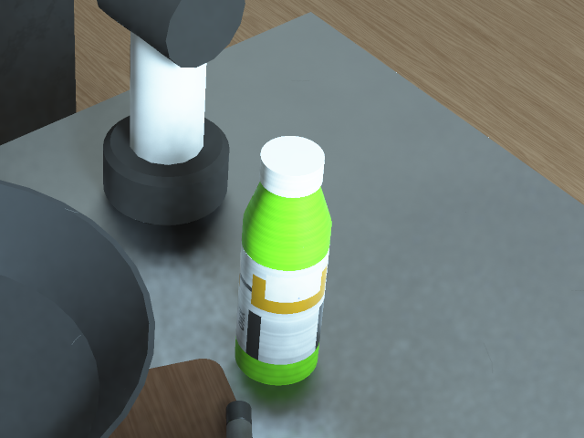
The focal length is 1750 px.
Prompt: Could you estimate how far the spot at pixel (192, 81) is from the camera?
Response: 92.8 cm

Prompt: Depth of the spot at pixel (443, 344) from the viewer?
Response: 91.6 cm

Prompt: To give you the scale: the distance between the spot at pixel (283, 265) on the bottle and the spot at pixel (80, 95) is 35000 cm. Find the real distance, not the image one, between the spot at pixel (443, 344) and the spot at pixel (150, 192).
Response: 17.9 cm

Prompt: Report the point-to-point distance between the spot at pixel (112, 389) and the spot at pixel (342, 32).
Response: 164.5 cm

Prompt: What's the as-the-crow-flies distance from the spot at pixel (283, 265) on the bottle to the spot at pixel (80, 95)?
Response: It looks closer to 150.8 cm, so I'd double-check that 35000 cm.

